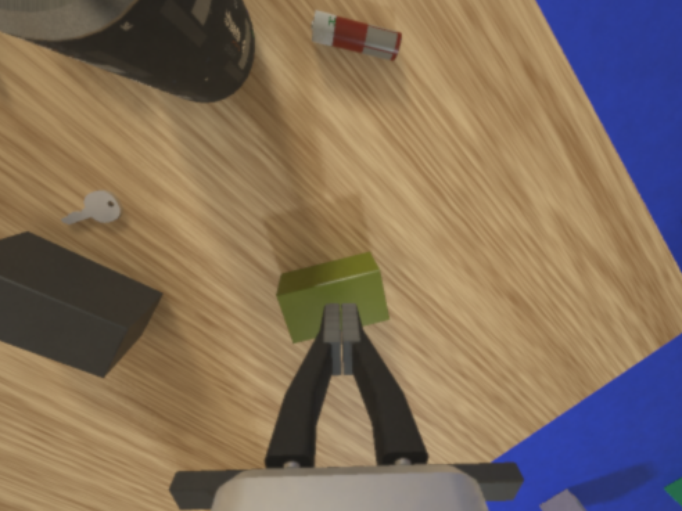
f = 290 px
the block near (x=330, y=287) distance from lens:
192 mm.
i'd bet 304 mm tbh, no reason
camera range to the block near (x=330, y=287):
192 mm.
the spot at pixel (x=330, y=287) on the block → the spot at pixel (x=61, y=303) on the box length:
155 mm.
